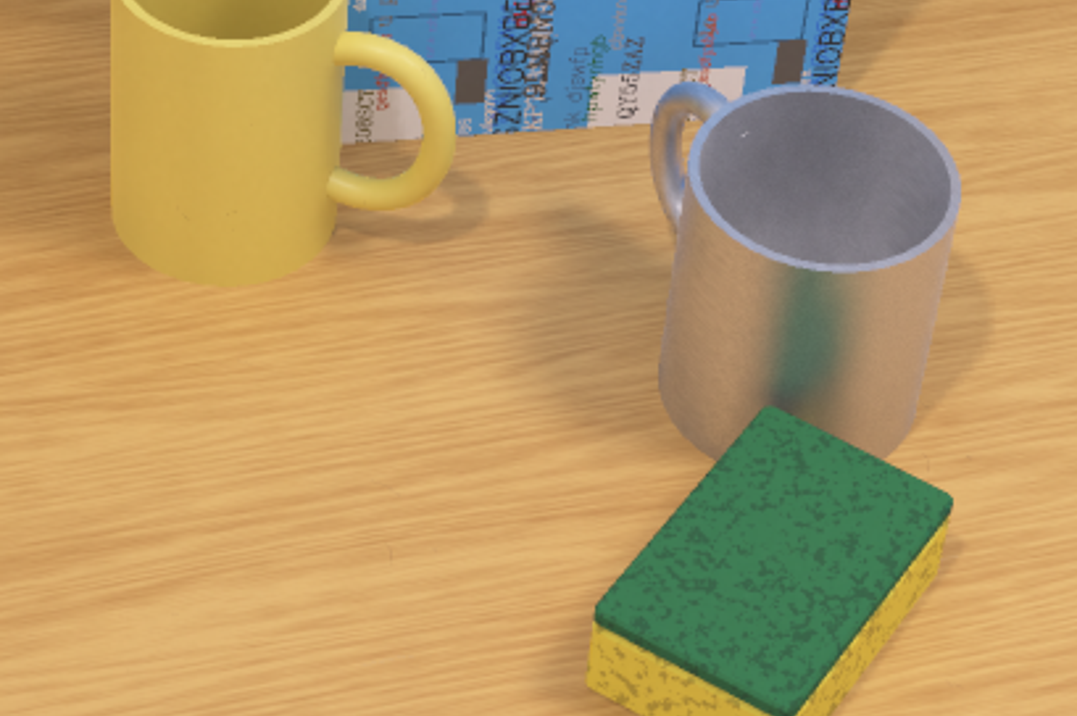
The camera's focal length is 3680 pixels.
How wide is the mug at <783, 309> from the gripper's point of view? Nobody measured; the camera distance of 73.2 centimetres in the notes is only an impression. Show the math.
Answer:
Distance from the camera ≈ 104.5 cm
Edge pixels: (672, 271), (944, 271)
Apparent span = 944 - 672 = 272 px
Actual span = distance from the camera · apparent span / focal length = 104.5 · 272 / 3680 = 7.7 cm
